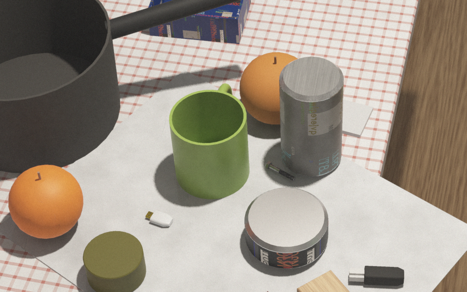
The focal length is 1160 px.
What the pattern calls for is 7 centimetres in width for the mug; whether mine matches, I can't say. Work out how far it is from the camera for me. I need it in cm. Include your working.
Real size ≈ 7.9 cm
Opposite edges: (172, 147), (247, 137)
Size in pixels = √((247 - 172)² + (147 - 137)²) = 76 px
Distance from the camera = focal length × real size / size in pixels = 1160 × 7.9 / 76 = 120.6 cm
